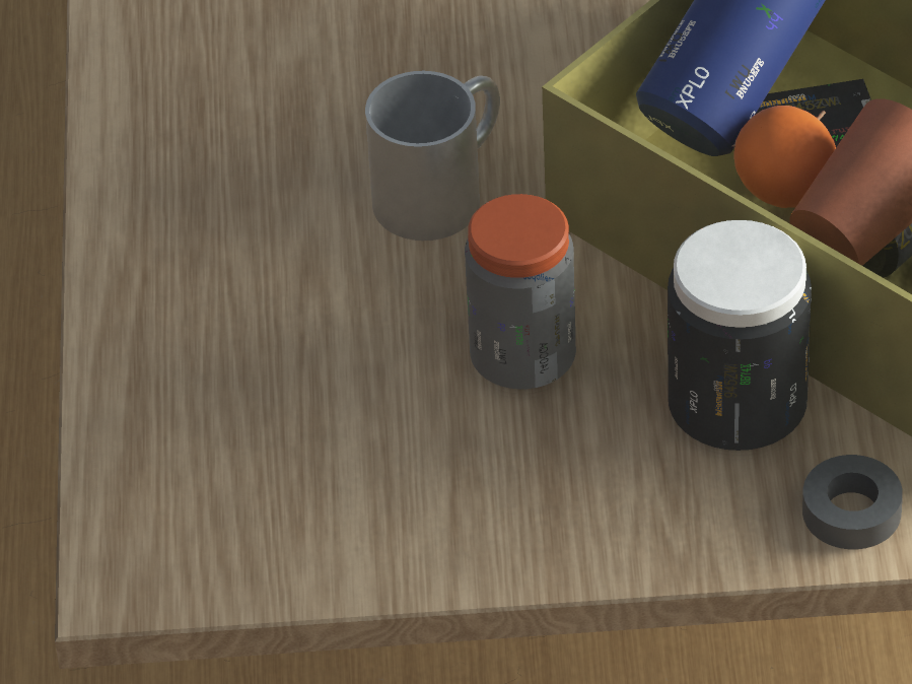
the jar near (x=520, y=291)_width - 0.2 ft
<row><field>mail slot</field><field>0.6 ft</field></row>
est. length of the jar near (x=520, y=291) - 0.4 ft
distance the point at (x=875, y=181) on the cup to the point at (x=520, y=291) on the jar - 0.8 ft
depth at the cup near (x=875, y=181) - 8.5 ft
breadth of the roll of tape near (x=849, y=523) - 0.2 ft
